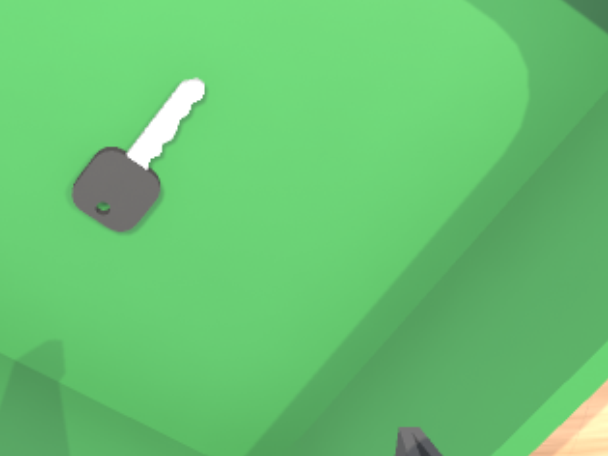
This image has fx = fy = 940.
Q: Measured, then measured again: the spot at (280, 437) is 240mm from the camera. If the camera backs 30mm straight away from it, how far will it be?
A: 270mm.
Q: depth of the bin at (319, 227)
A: 214mm.
